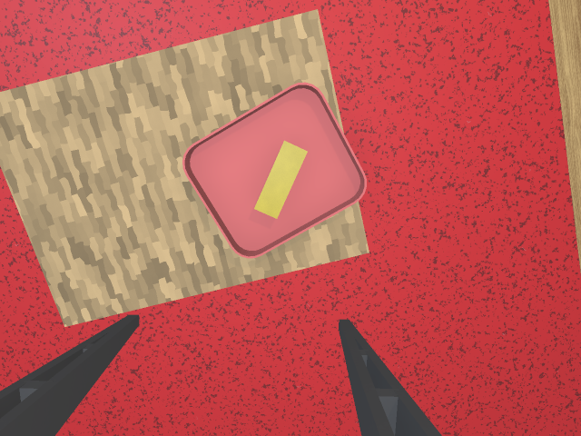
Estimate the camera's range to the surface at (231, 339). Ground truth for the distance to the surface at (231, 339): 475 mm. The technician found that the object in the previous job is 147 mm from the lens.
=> 475 mm.
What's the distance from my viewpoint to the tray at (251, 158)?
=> 428 mm.
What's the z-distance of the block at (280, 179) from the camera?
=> 409 mm.
